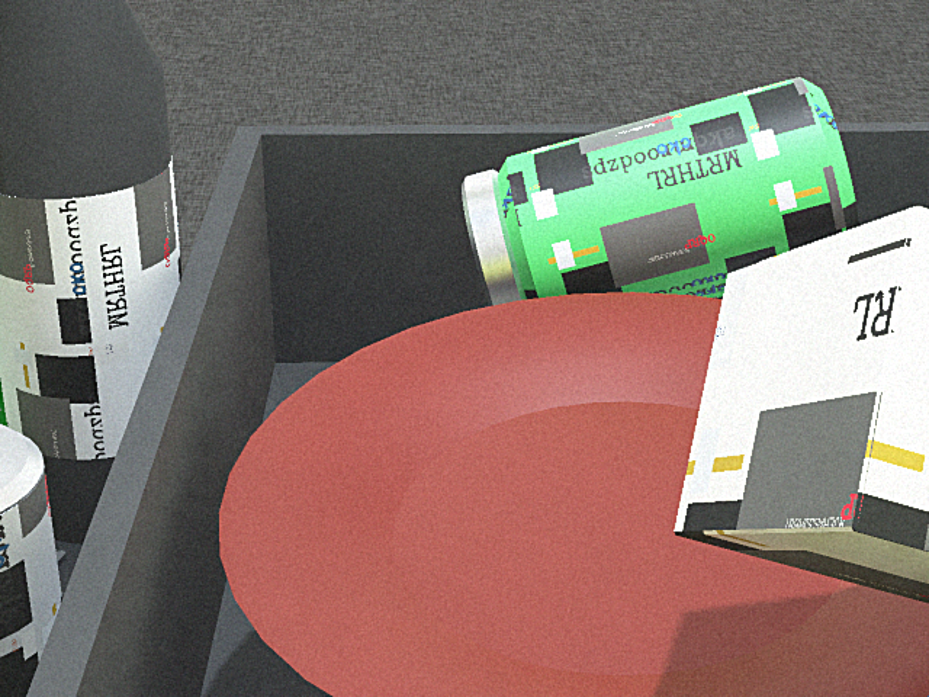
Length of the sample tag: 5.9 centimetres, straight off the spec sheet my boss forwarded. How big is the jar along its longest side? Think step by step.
Distance from the camera ~ 64.2 cm
Opposite edges: (476, 264), (845, 163)
Span in pixels = sqrt((845 - 476)**2 + (264 - 163)**2) = 383 px
Focal length ~ 1690 px
Actual span = distance from the camera * span in pixels / focal length = 64.2 * 383 / 1690 = 14.5 cm
